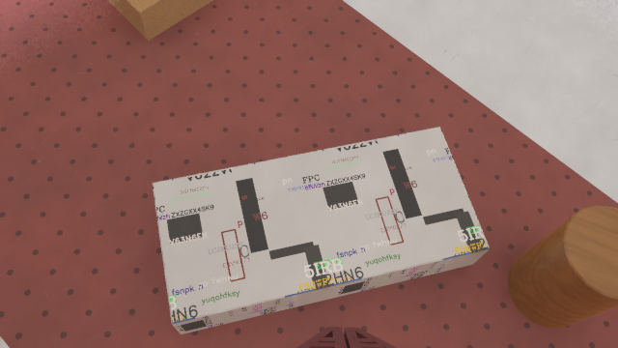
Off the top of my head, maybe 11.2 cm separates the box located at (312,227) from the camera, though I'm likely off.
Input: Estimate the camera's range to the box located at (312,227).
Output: approx. 34.3 cm
